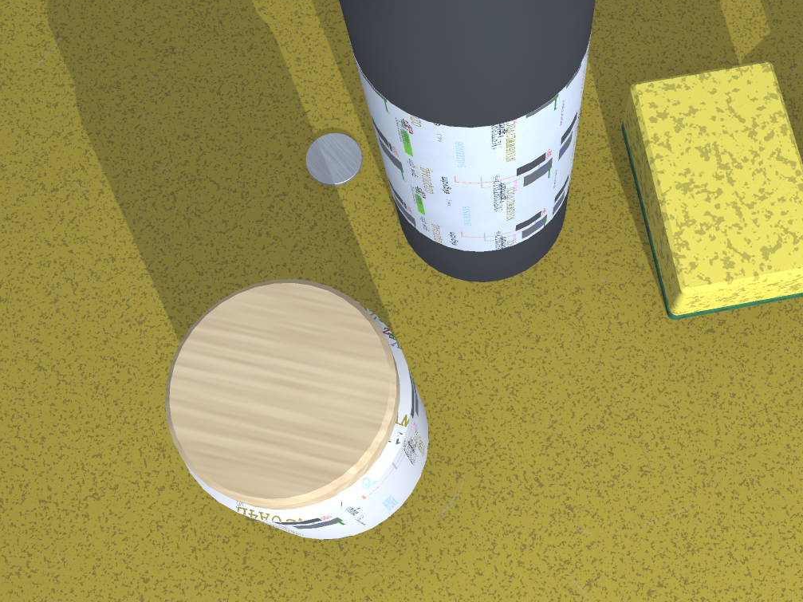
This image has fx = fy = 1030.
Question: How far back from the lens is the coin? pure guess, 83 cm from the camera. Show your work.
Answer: Actual span: about 2.6 cm
Edges: (314, 179), (354, 139)
Span in the image = sqrt((354 - 314)^2 + (179 - 139)^2) = 57 px
Depth = focal length * actual span / span in the image = 1030 * 2.6 / 57 = 47.0 cm
